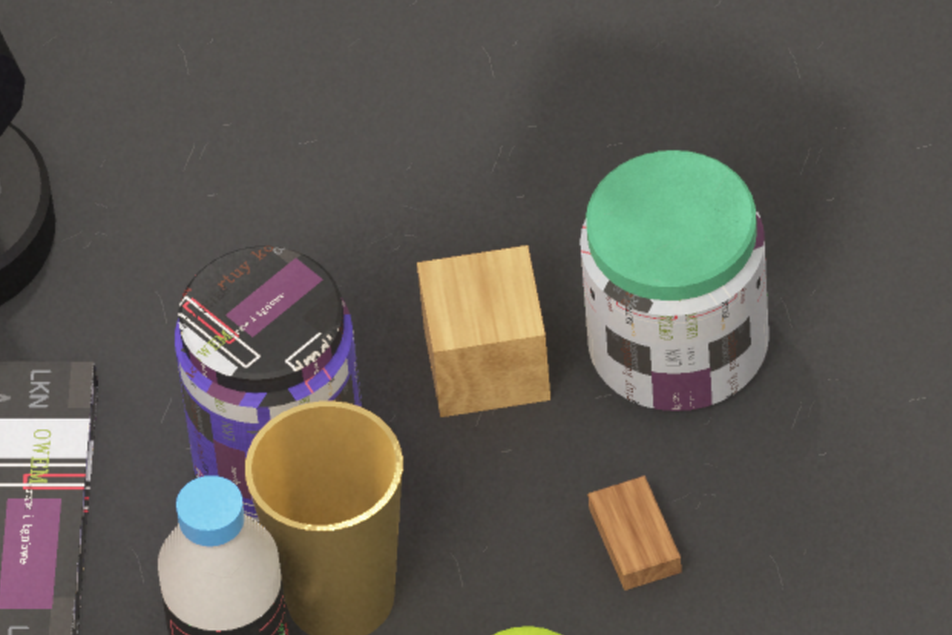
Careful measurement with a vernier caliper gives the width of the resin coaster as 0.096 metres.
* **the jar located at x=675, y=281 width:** 0.09 metres.
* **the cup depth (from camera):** 3.72 metres.
